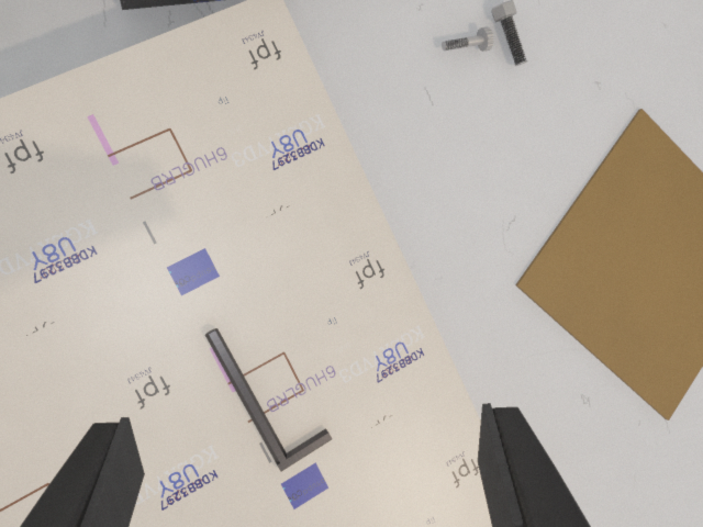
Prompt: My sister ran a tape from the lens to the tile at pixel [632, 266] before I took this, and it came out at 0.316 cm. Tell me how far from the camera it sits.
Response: It looks closer to 0.316 m, so I'd double-check that 0.316 cm.

